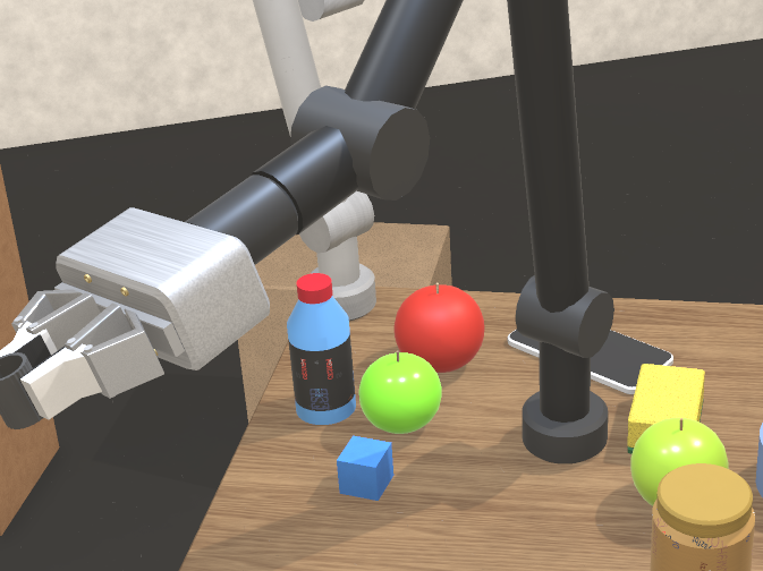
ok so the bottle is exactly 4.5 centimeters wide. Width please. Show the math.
Real span = 4.5 cm (as stated)
Answer: 4.5 cm
